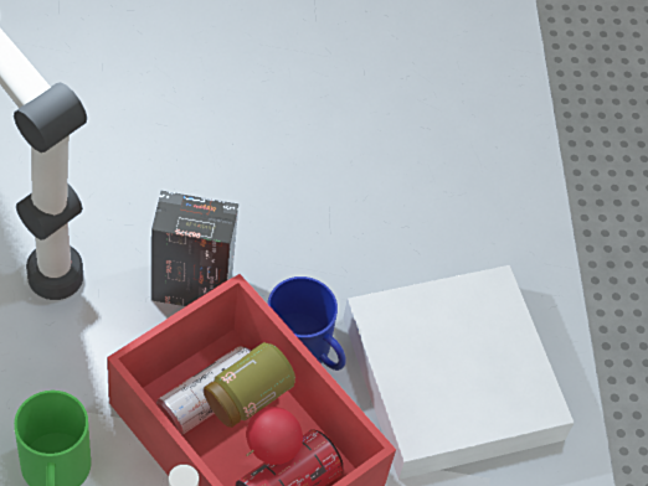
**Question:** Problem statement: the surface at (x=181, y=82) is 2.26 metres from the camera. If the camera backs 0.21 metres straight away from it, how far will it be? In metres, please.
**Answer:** 2.47 metres

